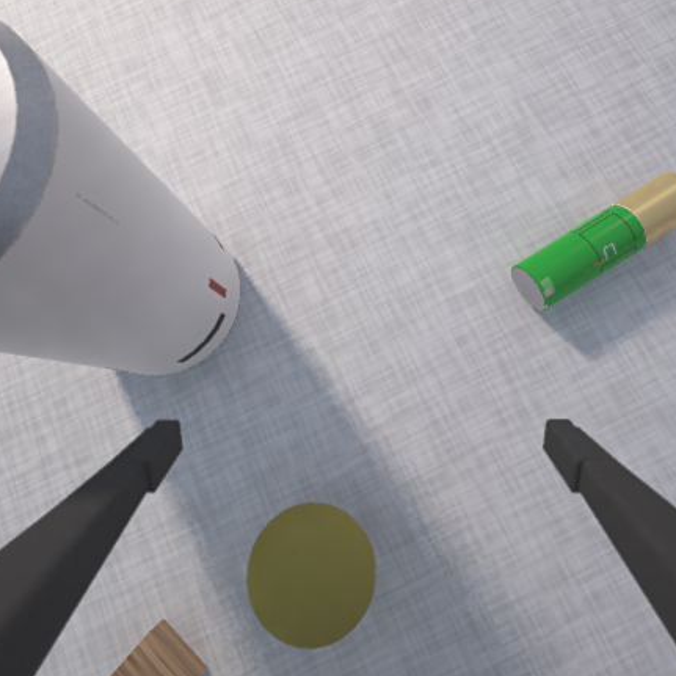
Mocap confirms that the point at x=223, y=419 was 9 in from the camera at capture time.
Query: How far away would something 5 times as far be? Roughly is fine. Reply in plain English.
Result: It works out to 45 in.
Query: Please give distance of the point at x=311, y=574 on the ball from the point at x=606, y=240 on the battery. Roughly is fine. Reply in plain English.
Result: Straight line: 7 in.
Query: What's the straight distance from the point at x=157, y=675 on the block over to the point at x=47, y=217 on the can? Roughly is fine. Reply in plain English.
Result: 7 in
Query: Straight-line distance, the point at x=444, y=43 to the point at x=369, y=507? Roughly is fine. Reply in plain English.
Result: I get 9 in.
